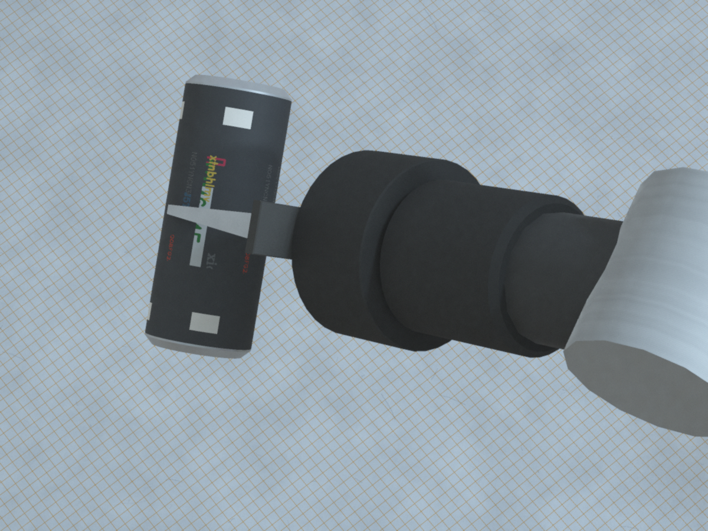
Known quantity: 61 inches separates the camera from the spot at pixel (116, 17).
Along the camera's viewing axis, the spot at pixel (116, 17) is 61 inches out.
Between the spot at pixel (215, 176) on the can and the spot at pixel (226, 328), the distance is 2.2 inches.
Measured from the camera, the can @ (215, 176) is 26.3 inches away.
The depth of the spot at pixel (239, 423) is 55.3 inches.
